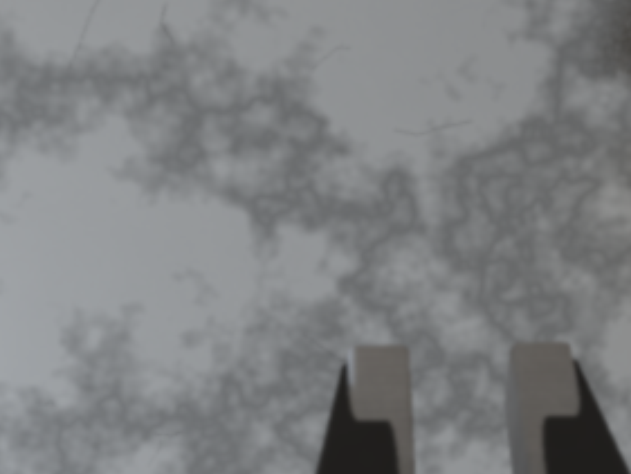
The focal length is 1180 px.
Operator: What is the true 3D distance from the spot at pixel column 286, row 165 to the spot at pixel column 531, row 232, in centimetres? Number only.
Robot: 3.8
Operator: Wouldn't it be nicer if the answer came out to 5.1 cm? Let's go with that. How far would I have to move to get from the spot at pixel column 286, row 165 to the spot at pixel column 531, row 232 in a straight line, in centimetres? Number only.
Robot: 3.8
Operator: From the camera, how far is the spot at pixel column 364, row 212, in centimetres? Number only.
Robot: 17.2
